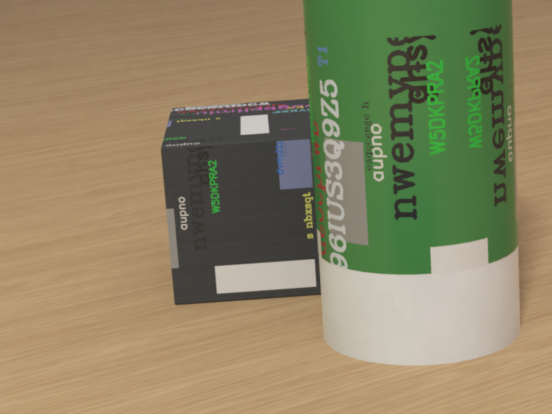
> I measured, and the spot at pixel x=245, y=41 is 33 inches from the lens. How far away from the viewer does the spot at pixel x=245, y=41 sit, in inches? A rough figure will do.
33 inches
